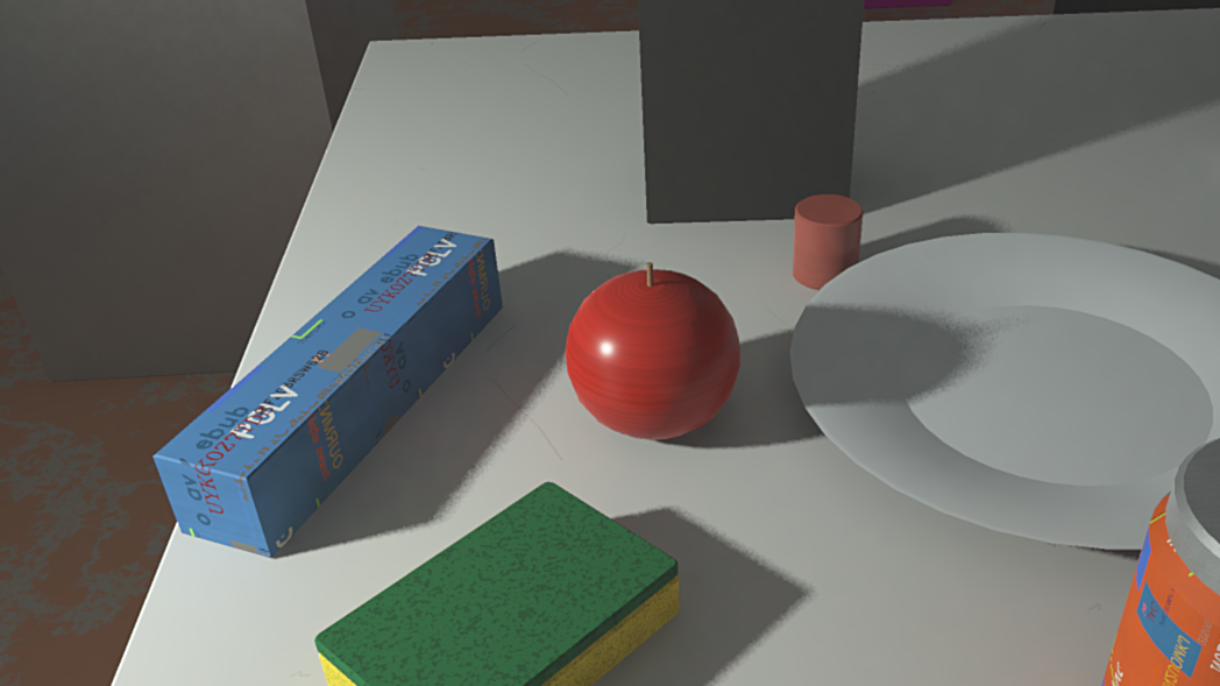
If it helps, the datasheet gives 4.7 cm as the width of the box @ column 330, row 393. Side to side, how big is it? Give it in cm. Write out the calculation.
True size ≈ 4.7 cm (from the question)
So the width is 4.7 cm.
